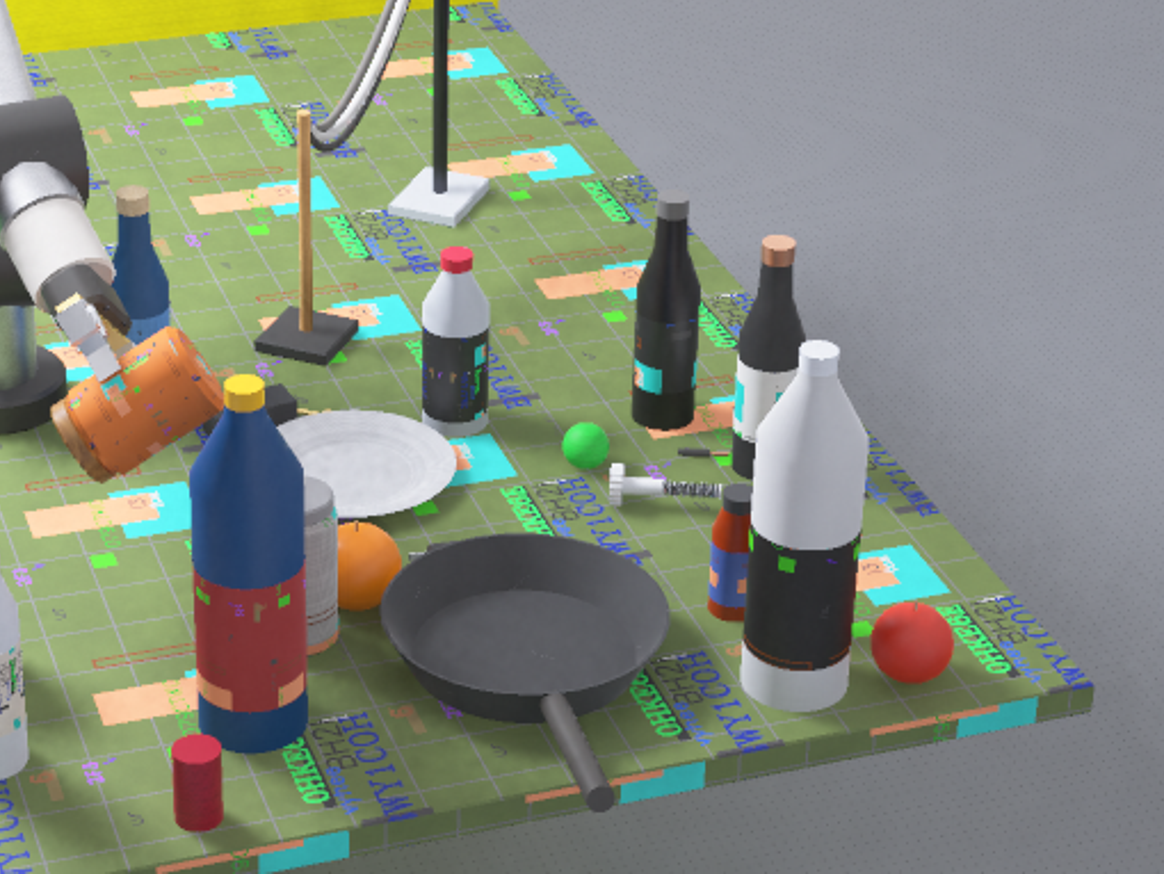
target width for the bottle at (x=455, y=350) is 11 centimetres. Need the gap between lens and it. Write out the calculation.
Actual span: about 5.9 cm
Edges: (423, 341), (487, 341)
Span in pixels = 487 - 423 = 64 px
Focal length: about 2990 px
Depth = focal length * actual span / span in pixels = 2990 * 5.9 / 64 = 275.6 cm
